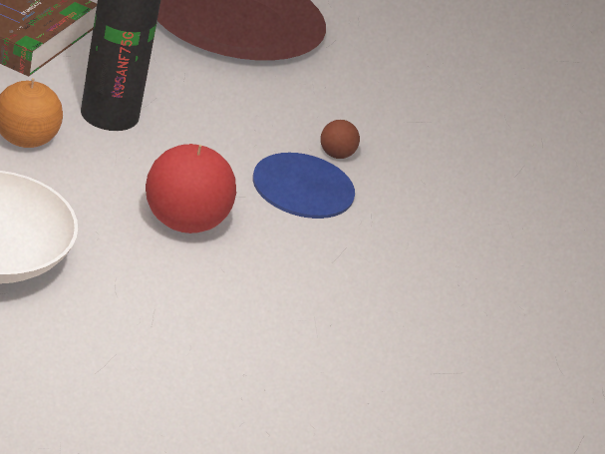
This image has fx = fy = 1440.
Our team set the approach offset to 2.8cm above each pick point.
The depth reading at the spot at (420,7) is 177.6cm.
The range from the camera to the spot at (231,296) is 126.3cm.
